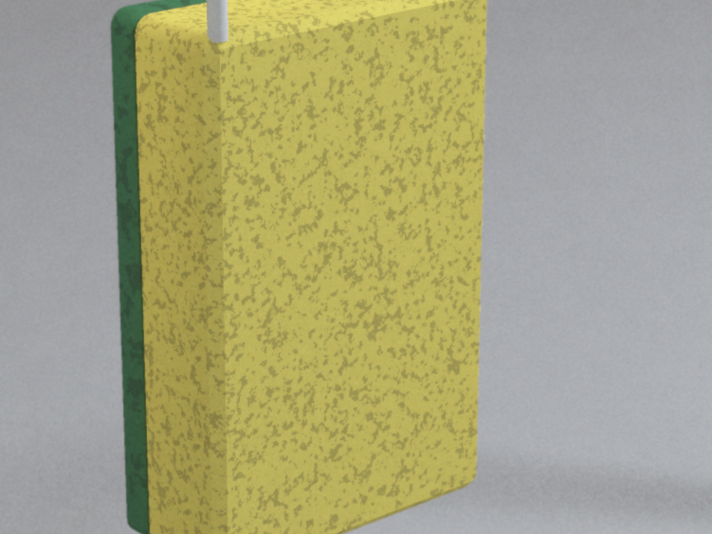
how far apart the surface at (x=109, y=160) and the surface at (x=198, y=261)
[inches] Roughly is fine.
30
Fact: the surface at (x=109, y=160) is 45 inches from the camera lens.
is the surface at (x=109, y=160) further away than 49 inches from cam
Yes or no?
No
